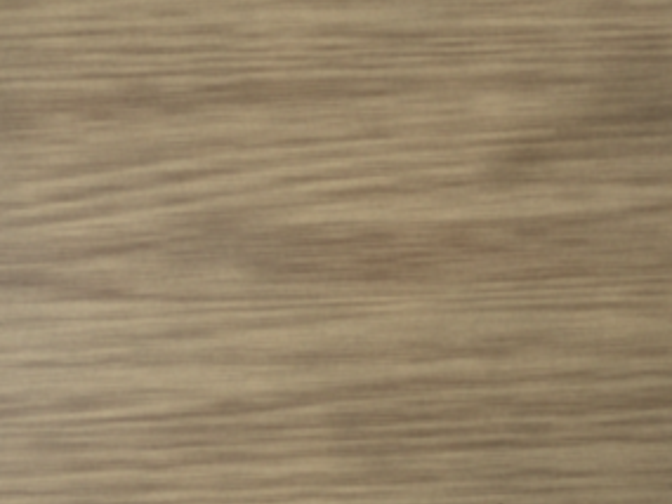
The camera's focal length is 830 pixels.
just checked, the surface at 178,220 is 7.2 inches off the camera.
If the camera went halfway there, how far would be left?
Going by the figure you gave, it's 3.6 inches.
